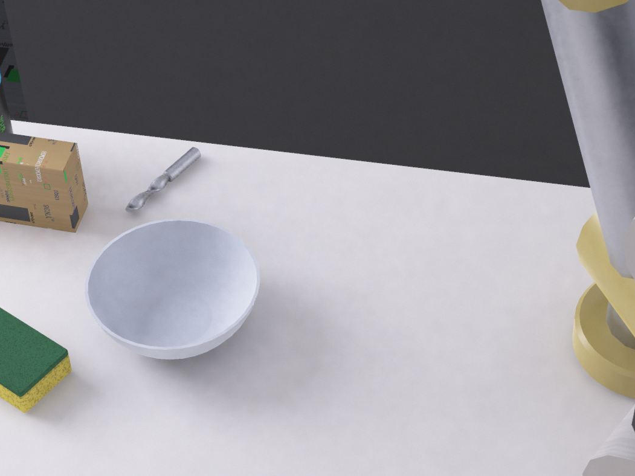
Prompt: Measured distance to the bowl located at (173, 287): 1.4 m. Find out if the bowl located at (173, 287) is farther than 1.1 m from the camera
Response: Yes.

